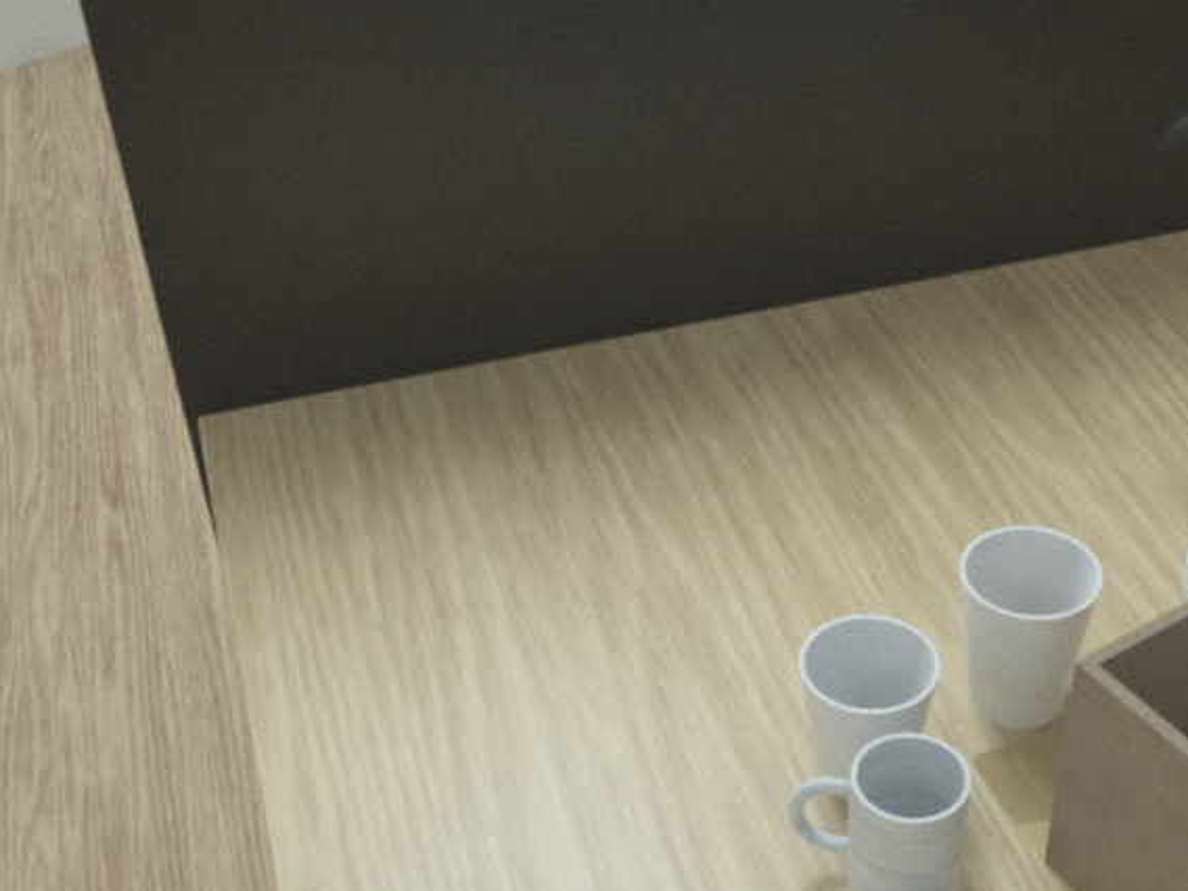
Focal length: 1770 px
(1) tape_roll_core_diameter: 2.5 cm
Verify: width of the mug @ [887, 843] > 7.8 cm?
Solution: yes
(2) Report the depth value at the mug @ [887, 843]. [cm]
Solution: Looks like 101 cm.
